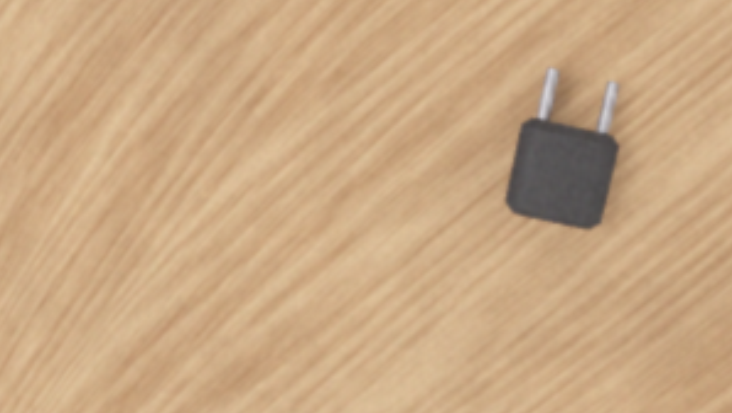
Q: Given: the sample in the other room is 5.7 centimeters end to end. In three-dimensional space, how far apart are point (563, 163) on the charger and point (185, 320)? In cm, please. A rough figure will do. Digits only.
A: 15
